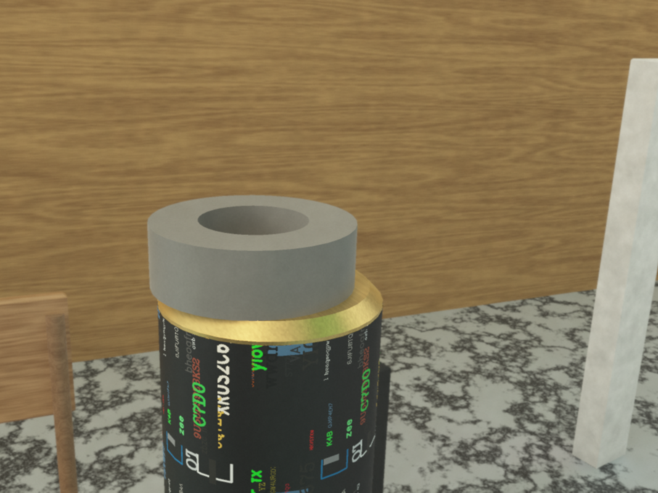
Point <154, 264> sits 8 inches from the camera.
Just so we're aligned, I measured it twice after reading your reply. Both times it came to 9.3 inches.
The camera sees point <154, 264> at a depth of 9.3 inches.
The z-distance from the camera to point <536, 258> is 162.6 inches.
